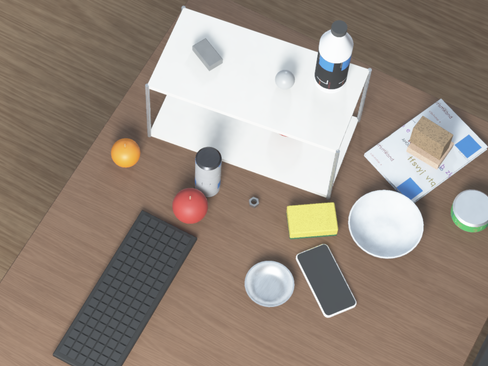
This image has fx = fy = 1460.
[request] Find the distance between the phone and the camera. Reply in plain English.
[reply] It's 2.95m away.
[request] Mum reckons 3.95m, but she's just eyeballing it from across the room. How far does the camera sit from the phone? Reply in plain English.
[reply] It's roughly 2.95m from the lens.
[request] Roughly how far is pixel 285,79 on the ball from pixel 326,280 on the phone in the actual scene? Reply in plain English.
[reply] About 0.42m apart.
